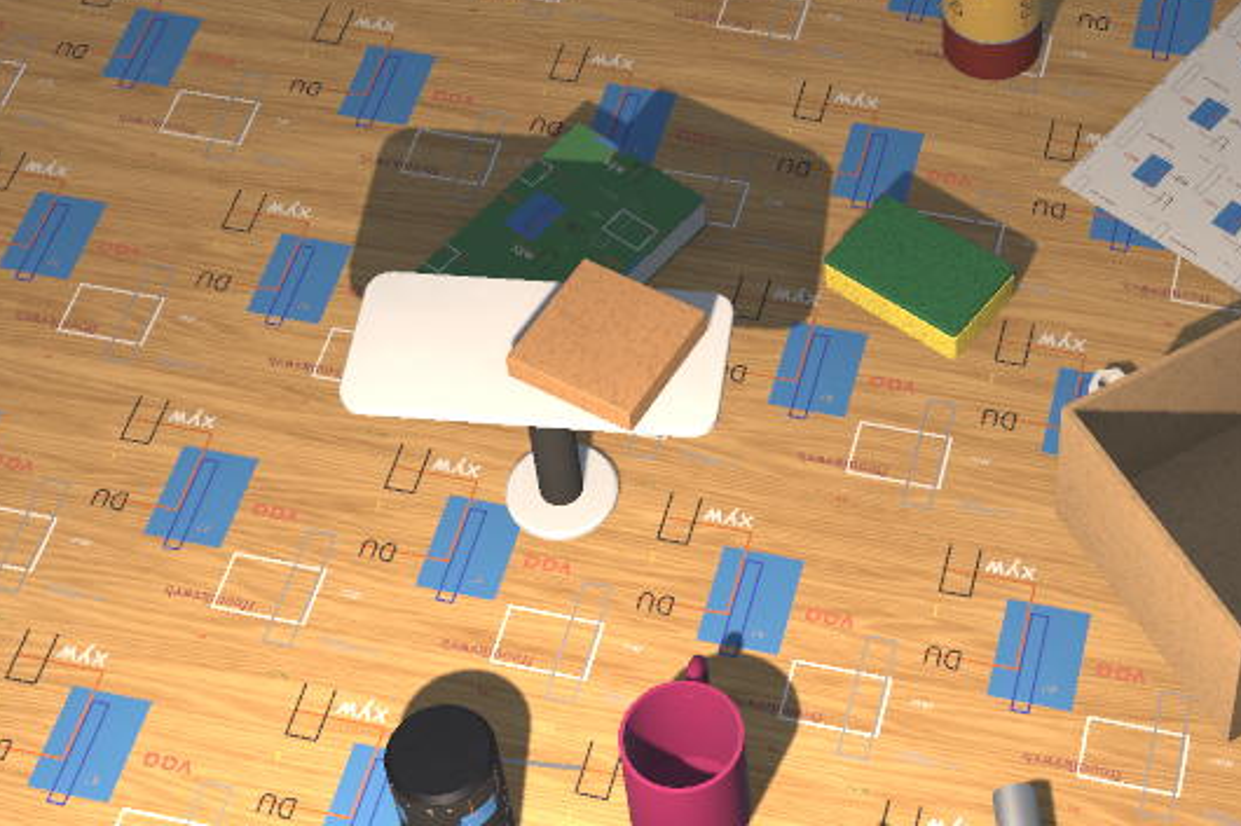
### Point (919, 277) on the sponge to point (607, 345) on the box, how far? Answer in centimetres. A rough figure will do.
30

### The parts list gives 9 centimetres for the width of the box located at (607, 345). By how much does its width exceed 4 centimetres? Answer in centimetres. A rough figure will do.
5

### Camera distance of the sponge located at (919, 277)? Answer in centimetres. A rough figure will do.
190

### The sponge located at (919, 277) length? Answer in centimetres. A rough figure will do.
11

